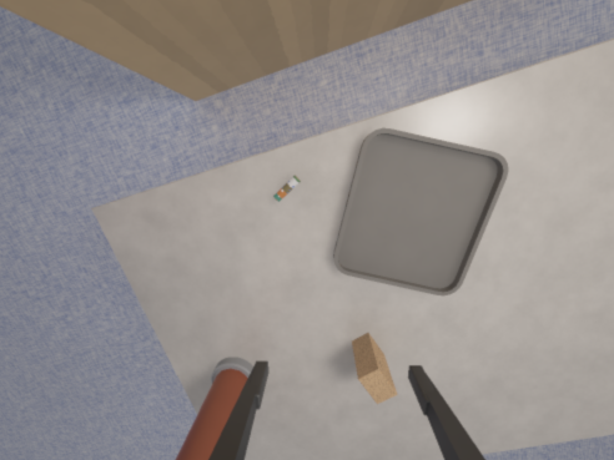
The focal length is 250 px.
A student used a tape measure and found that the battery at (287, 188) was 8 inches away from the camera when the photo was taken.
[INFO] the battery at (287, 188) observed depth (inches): 8
